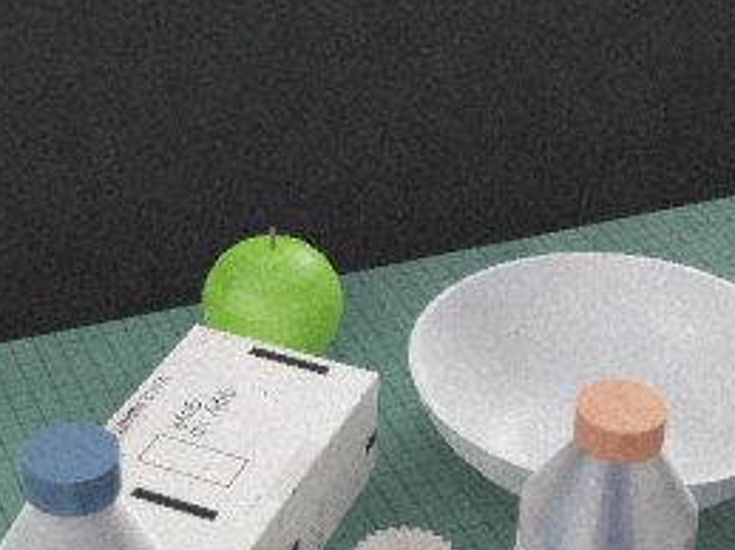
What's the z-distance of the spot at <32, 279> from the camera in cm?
106.8cm.
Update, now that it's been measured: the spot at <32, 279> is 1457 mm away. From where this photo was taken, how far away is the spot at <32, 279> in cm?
145.7cm.
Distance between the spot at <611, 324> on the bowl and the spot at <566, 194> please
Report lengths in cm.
35.9cm.
